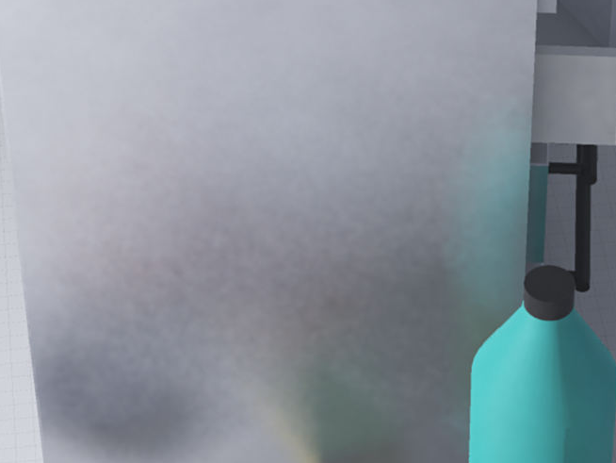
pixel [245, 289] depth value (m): 1.98
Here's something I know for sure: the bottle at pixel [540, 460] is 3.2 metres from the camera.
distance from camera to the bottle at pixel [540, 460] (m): 3.2
